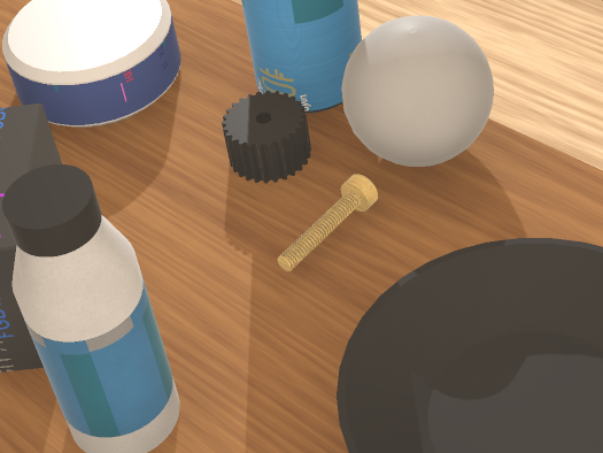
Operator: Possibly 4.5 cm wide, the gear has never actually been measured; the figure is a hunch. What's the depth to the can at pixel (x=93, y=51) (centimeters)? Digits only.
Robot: 60.7
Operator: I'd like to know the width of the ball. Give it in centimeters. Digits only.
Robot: 6.4
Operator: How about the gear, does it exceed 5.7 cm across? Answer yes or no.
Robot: No.
